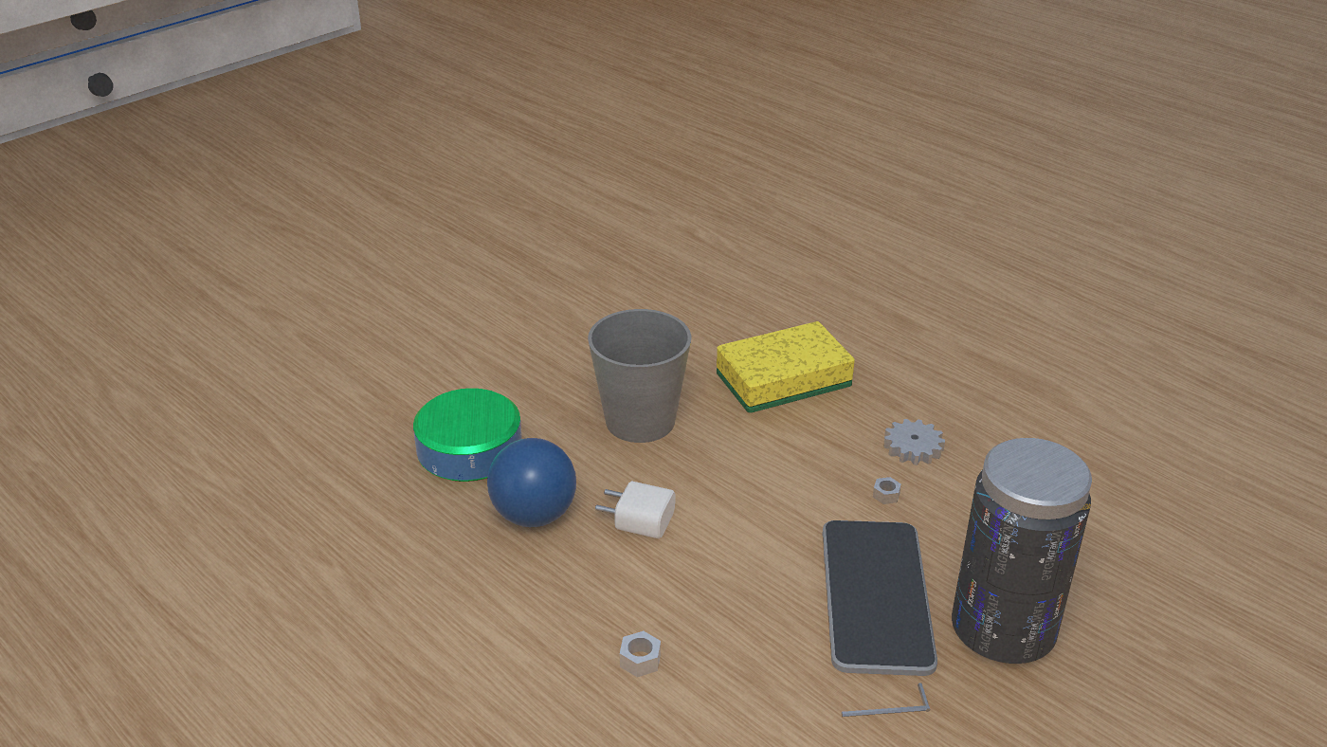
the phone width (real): 0.07 meters
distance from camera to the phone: 0.937 meters
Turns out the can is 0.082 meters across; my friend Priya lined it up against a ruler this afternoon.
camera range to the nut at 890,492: 1.021 meters
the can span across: 0.082 meters
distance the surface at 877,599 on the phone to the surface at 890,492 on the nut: 0.115 meters
